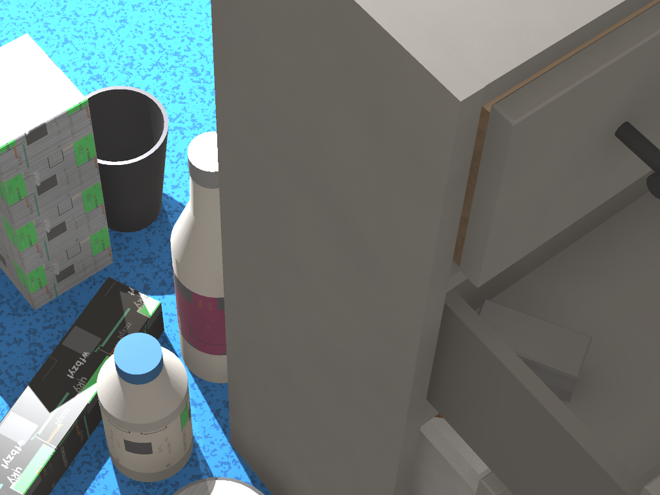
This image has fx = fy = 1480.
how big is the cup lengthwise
4.4 inches
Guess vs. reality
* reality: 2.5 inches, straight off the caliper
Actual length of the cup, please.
2.5 inches
